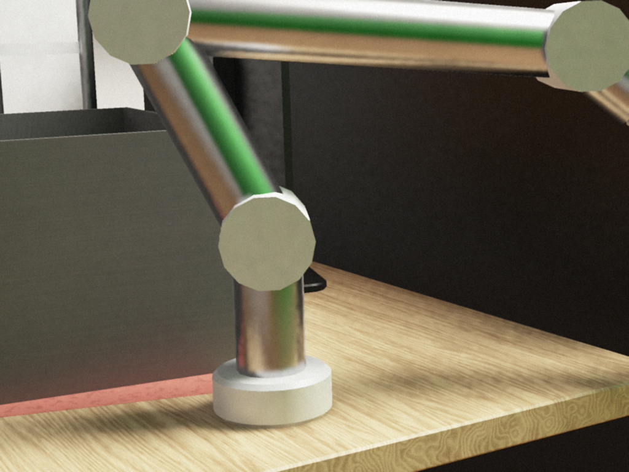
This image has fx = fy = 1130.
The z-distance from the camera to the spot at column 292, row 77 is 177.2 cm.
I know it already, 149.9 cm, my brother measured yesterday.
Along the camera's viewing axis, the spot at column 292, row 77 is 149.9 cm out.
